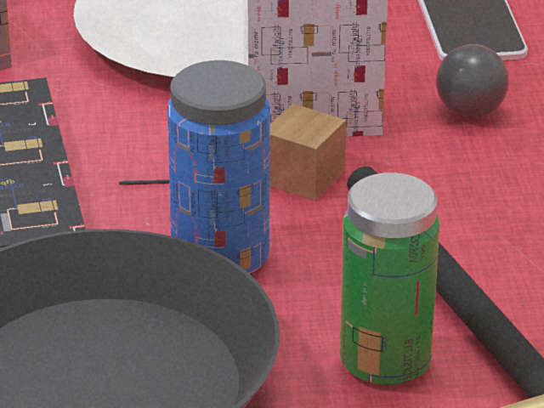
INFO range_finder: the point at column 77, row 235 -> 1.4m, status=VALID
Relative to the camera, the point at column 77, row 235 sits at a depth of 1.4m.
